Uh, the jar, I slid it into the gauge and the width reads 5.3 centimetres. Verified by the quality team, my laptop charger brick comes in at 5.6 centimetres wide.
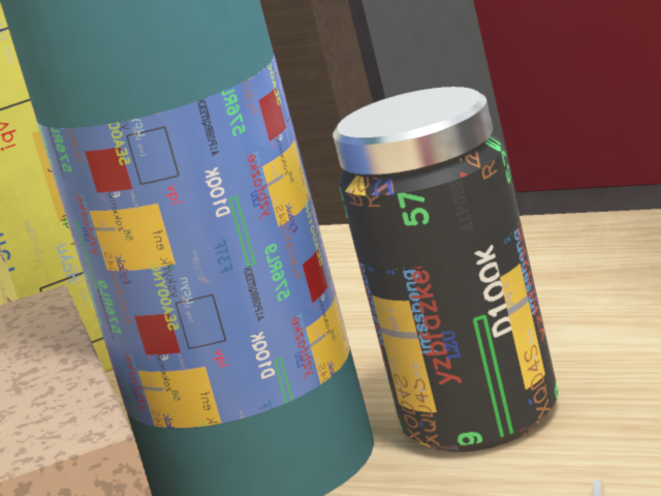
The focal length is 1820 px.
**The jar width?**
5.3 centimetres

